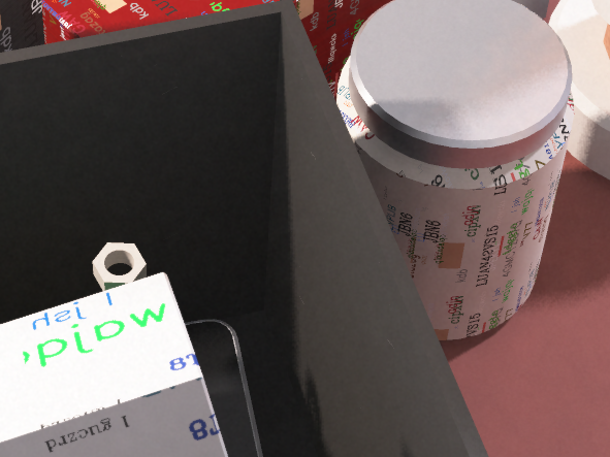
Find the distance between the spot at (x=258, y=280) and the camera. 76.2 cm
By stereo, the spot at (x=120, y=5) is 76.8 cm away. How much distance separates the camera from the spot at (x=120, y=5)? 76.8 cm
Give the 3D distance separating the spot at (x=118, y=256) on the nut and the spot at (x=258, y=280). 10.4 cm
